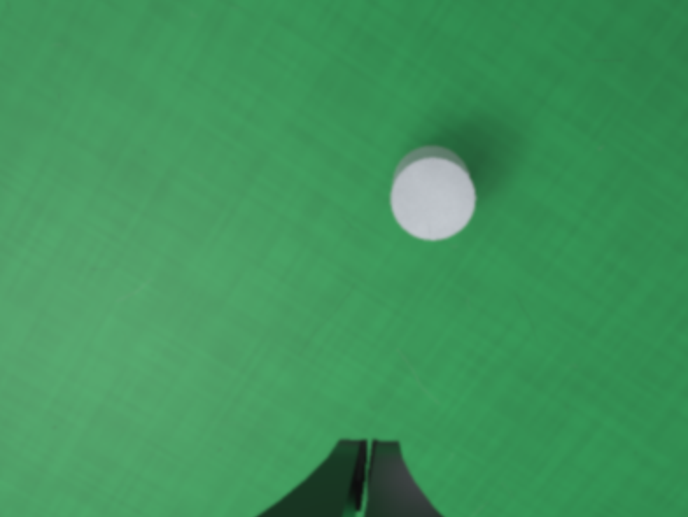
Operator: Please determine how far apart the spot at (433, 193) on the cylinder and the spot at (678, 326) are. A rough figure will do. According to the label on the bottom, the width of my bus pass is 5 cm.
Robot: about 11 cm
